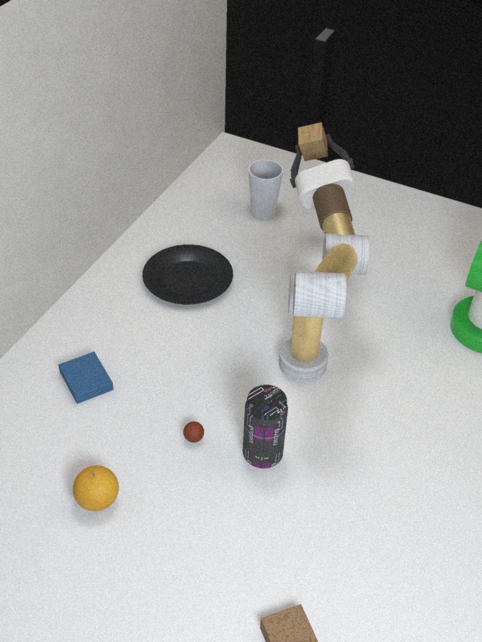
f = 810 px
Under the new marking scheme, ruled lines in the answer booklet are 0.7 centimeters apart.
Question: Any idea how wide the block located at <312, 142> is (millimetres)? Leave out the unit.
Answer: 49

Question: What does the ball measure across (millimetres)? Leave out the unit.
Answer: 32

